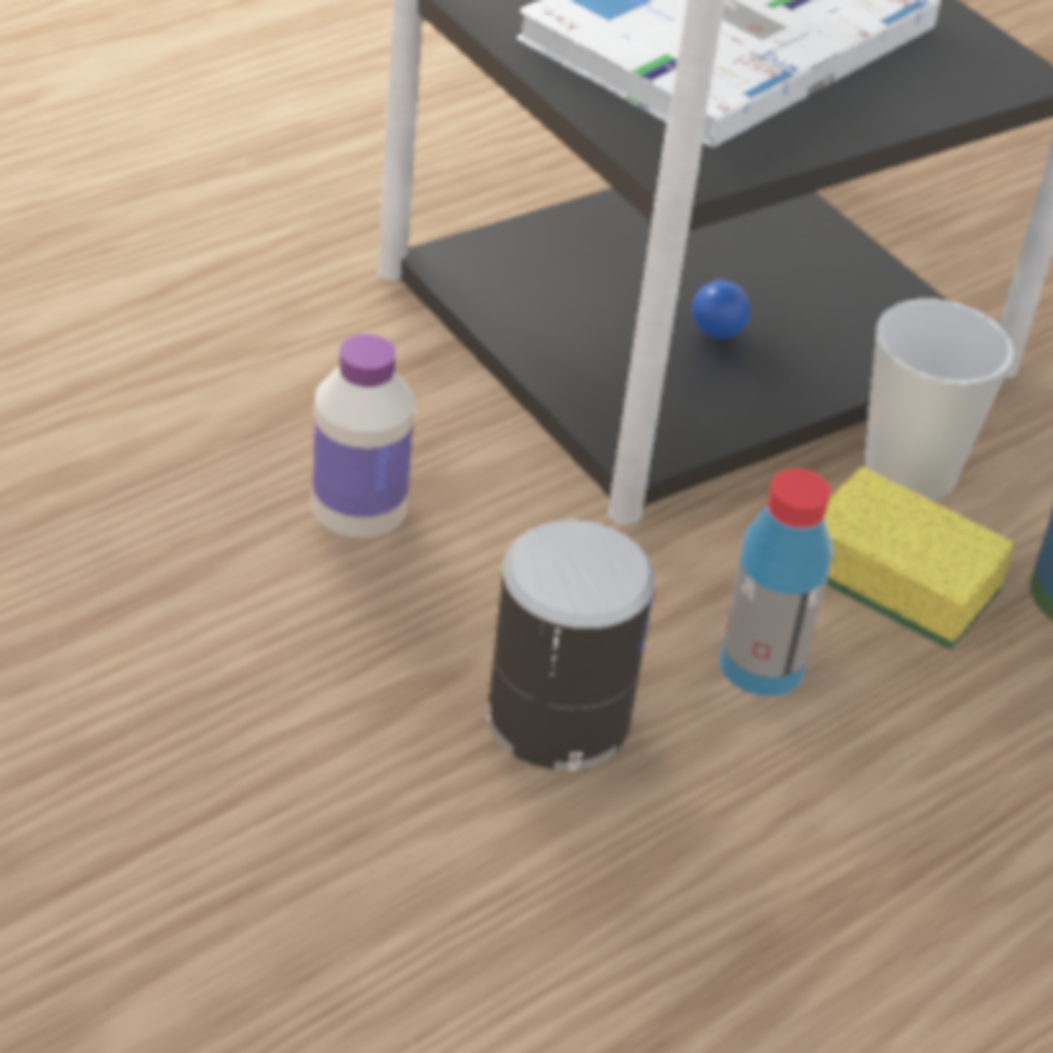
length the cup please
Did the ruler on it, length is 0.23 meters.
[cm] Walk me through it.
Real size: about 23.0 cm (from the question)
So the length is 23.0 cm.
